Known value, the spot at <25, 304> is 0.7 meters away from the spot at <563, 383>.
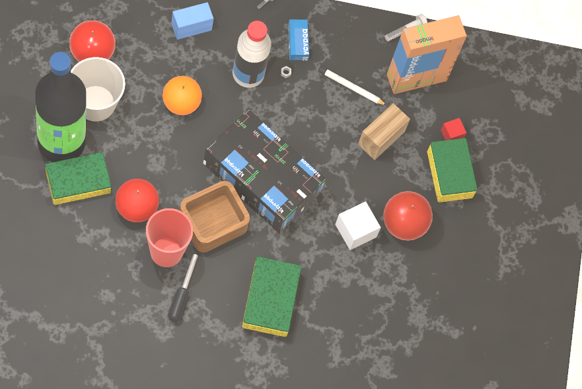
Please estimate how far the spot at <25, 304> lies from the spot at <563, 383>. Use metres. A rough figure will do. 0.7 meters.
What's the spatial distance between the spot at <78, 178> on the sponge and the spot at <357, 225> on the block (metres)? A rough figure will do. 0.4 meters.
